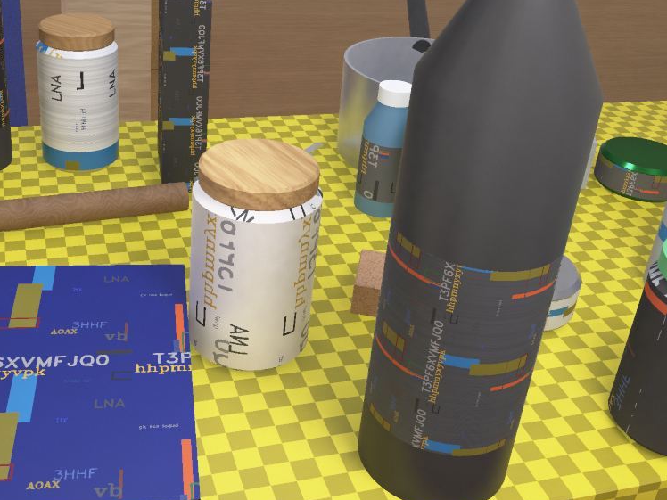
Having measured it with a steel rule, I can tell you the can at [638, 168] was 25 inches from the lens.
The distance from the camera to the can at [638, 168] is 25 inches.
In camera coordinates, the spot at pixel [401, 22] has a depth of 117 inches.
